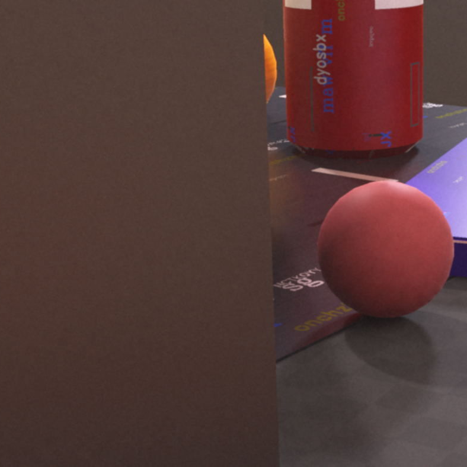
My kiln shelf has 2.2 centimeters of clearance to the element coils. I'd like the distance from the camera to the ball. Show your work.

Actual size ≈ 4.1 cm
Endpoints: (337, 297), (433, 201)
Size in pixels = √((433 - 337)² + (297 - 201)²) = 136 px
Focal length ≈ 1130 px
Depth = focal length × actual size / size in pixels = 1130 × 4.1 / 136 = 34.1 cm
